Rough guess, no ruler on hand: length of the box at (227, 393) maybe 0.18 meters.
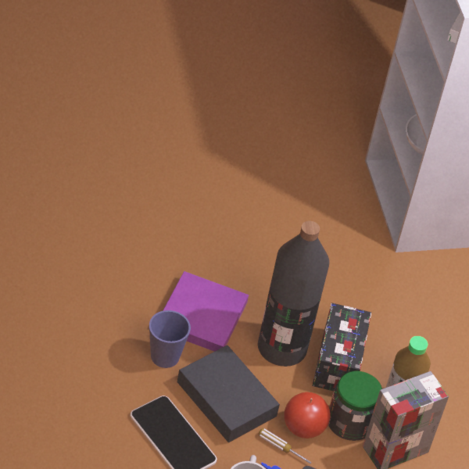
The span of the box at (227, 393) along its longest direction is 0.15 meters.
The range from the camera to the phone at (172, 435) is 2.9 meters.
